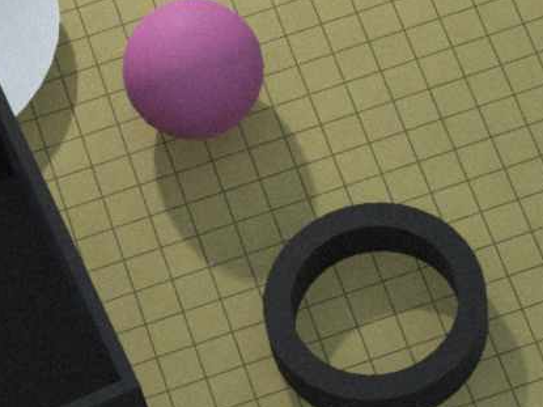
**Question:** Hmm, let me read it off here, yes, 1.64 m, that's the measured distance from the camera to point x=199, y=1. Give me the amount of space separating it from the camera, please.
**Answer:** 1.64 m

